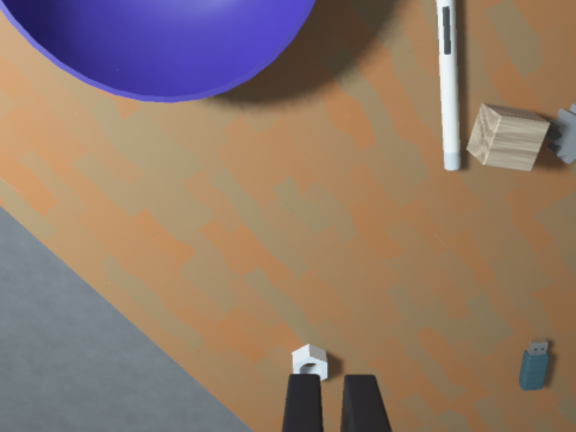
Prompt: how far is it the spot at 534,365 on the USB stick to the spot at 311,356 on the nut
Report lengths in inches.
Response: 6.8 inches

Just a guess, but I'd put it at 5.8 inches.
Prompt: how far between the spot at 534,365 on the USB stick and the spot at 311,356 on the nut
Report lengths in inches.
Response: 6.8 inches

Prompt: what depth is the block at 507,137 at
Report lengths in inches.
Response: 11 inches

